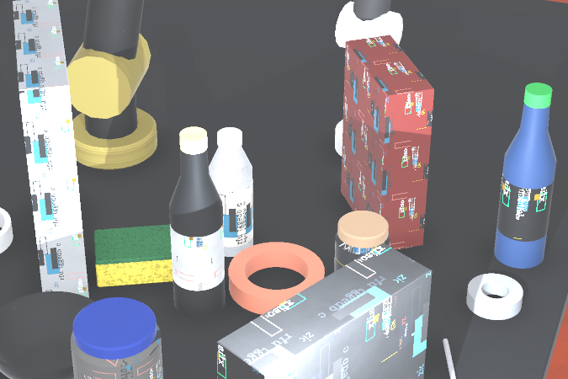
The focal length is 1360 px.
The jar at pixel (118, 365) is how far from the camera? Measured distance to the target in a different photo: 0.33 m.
1.31 m
